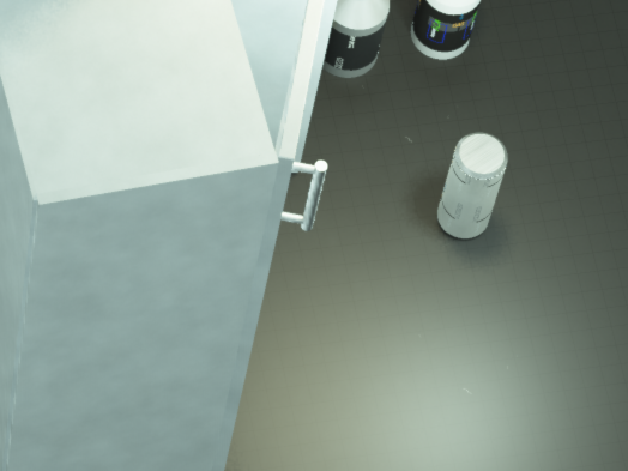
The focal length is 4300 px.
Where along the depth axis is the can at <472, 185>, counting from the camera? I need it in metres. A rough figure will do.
4.3 m.
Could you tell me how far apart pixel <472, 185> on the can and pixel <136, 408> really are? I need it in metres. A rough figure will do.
0.5 m.
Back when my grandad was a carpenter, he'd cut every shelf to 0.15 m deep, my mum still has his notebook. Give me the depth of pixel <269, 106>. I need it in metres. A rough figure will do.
4.3 m.
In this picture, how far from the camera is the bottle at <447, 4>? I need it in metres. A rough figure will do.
4.4 m.
